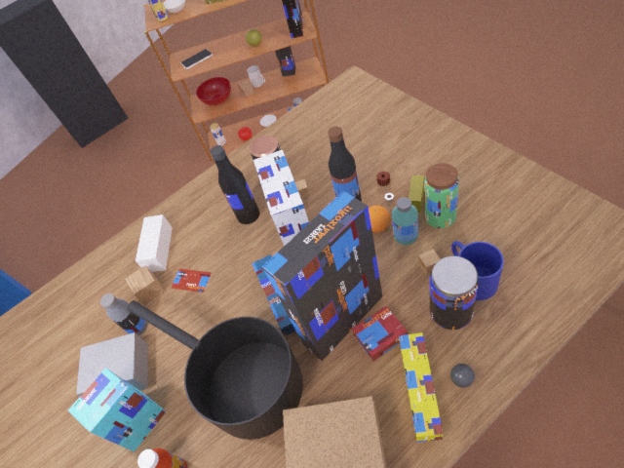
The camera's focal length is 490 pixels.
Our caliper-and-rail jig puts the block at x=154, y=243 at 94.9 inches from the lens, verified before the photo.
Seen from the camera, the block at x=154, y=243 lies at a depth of 94.9 inches.
